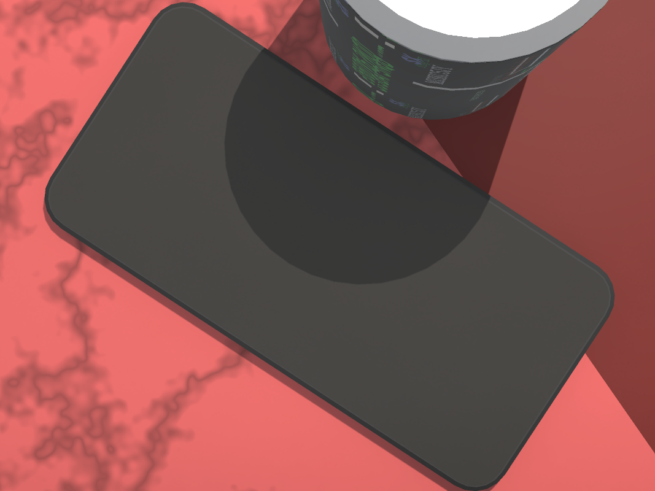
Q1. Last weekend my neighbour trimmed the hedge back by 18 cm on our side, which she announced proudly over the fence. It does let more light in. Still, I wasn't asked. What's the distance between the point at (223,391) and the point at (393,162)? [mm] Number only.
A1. 85

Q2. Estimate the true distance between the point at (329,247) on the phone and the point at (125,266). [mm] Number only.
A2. 60

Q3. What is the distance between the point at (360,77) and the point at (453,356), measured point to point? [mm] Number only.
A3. 87

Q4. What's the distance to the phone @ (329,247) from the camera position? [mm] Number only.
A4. 326

